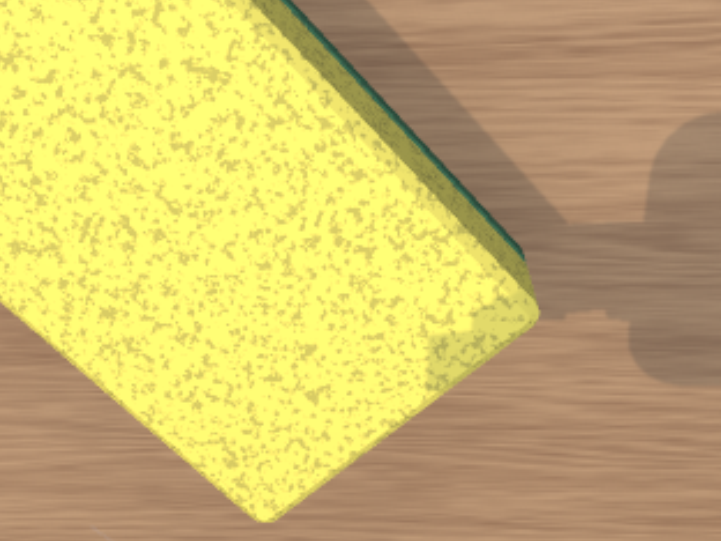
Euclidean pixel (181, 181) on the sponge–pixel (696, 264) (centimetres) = 10
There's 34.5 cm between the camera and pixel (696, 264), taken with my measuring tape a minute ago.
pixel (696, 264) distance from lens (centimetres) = 34.5
